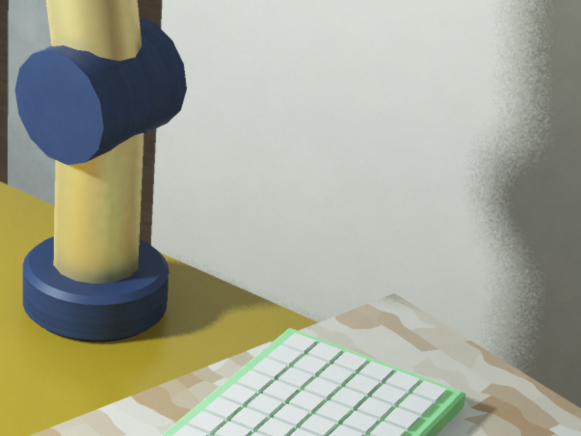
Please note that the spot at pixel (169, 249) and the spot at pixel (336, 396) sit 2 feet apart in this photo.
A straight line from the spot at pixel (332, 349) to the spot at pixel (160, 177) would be 2 feet long.
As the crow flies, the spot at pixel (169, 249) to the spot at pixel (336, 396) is 2 feet.
